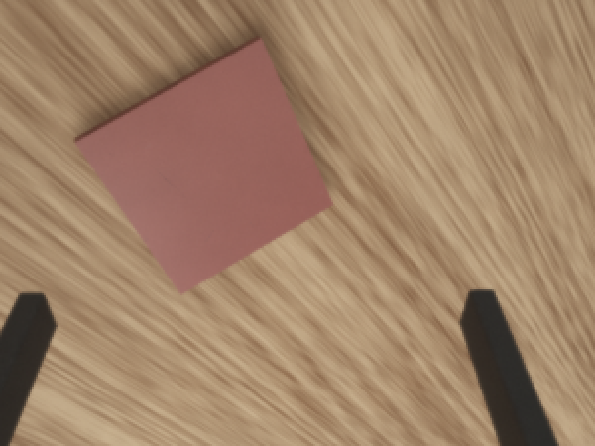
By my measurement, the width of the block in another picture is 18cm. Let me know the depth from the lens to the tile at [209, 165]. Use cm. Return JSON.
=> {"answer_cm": 20}
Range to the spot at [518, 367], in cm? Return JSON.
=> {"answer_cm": 9}
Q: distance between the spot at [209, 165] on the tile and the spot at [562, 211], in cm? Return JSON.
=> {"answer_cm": 18}
